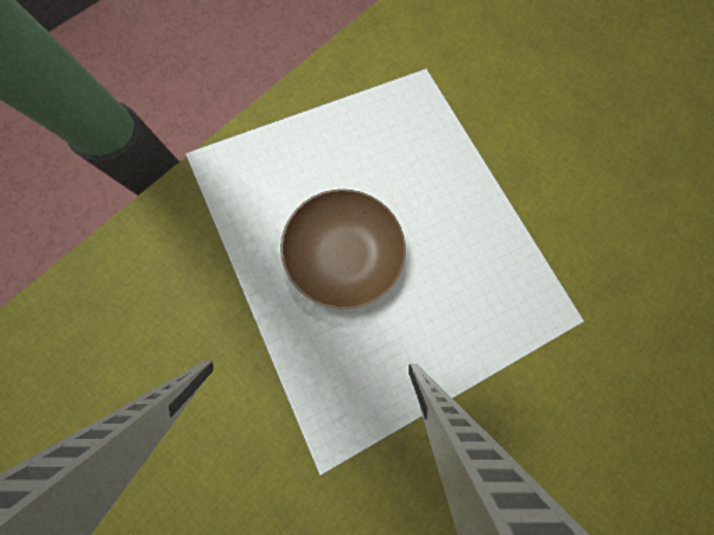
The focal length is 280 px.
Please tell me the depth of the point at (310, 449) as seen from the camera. Approximately 32.2 cm
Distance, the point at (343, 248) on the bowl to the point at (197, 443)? Approximately 27.9 cm
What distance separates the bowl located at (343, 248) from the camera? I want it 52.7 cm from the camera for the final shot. Approximately 37.3 cm
